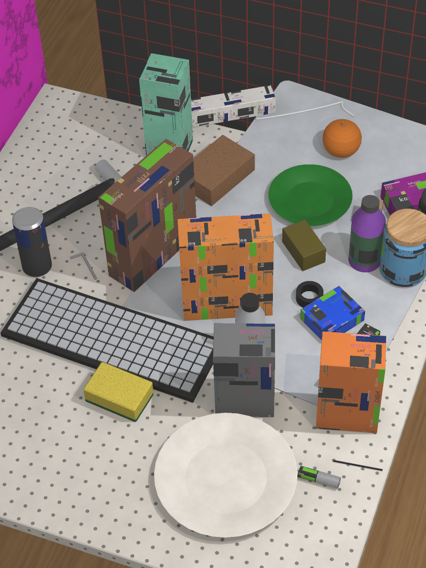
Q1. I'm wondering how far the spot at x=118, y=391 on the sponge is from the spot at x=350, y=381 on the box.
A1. Estimated: 0.38 metres.

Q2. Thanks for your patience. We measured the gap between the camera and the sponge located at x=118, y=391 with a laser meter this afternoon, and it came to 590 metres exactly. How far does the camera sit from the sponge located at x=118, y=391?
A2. About 2.14 metres, going by the photo. Is 590 metres a typo?

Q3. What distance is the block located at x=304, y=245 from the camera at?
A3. 2.32 metres from the camera.

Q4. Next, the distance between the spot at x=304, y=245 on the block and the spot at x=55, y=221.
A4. Just about 0.46 metres.

